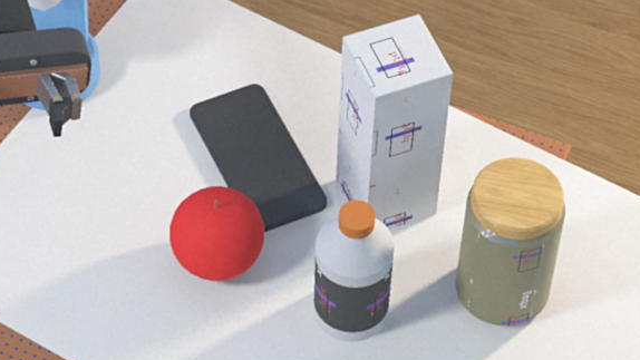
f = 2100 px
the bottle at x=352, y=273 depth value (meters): 1.73
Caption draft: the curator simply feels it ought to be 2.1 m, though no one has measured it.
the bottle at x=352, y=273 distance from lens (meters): 1.73
